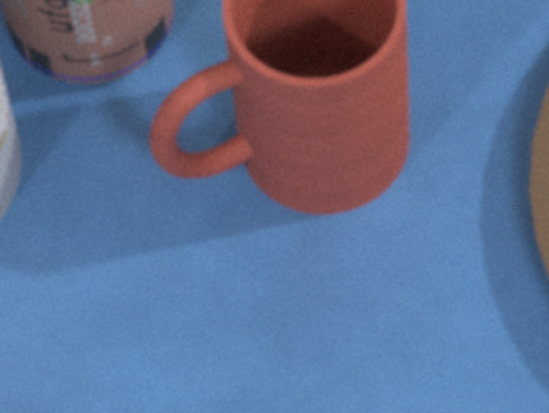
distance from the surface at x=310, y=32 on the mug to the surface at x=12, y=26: 11.4 cm.
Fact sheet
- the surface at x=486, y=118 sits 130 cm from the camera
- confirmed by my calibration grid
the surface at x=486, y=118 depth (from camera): 130 cm.
